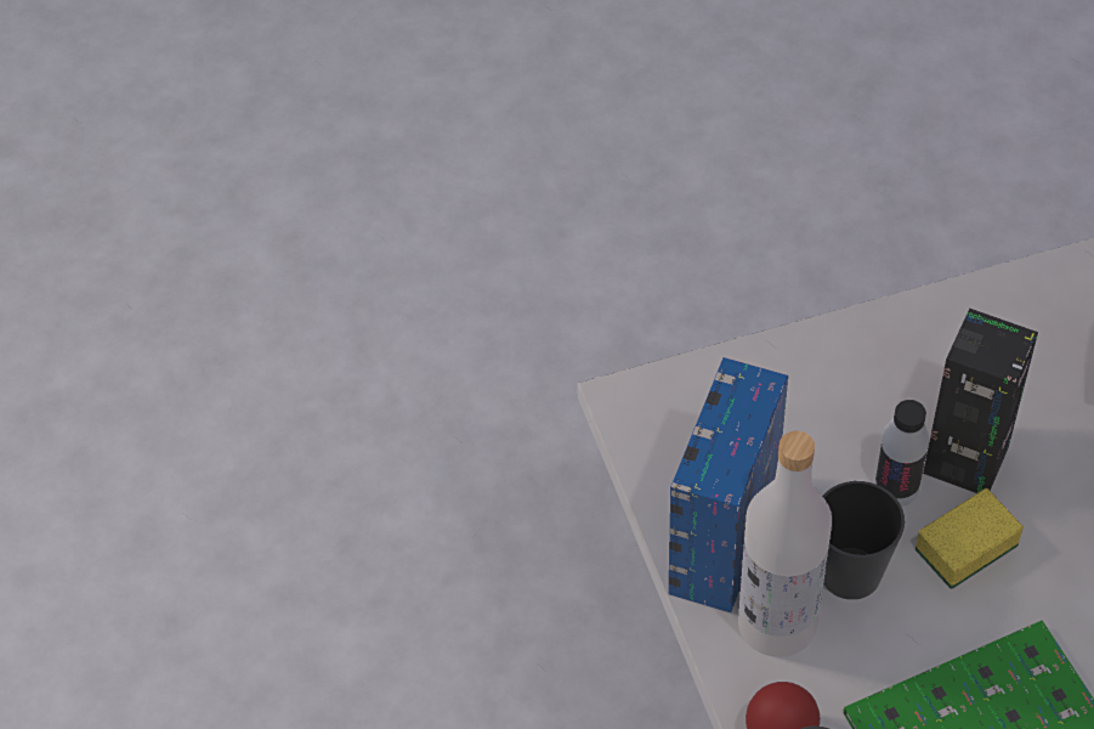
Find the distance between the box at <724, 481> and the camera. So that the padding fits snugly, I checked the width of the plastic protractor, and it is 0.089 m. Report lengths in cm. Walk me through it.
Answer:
Real size ≈ 7.3 cm
Edges: (677, 468), (755, 493)
Apparent size = √((755 - 677)² + (493 - 468)²) = 82 px
Focal length ≈ 2110 px
Depth = focal length · real size / apparent size = 2110 · 7.3 / 82 = 187.8 cm
